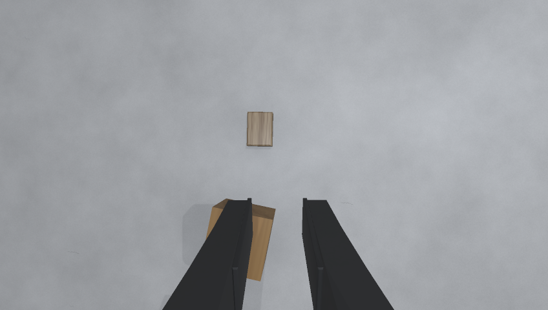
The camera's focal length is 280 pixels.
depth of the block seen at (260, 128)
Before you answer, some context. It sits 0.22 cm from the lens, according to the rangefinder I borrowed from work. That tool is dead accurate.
Roughly 0.216 m. The 0.22 cm figure must have the wrong number or unit.

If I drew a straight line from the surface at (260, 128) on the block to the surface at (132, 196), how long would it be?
0.122 m

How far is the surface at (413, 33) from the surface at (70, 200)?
0.317 m

